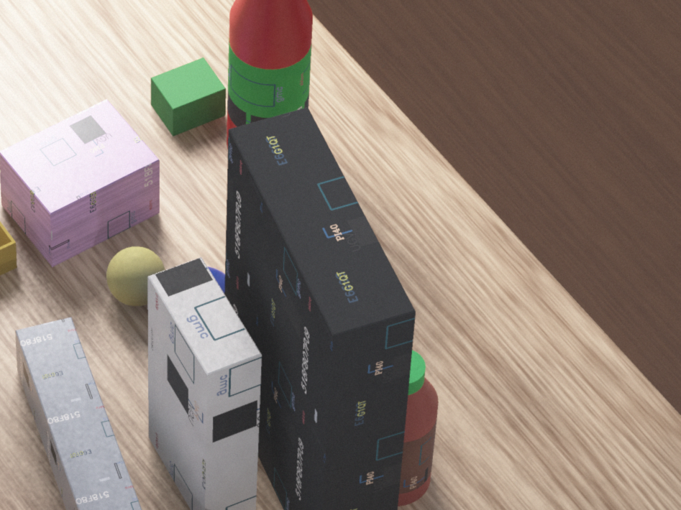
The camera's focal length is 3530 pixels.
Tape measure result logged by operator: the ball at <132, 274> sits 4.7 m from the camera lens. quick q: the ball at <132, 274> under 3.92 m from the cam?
no

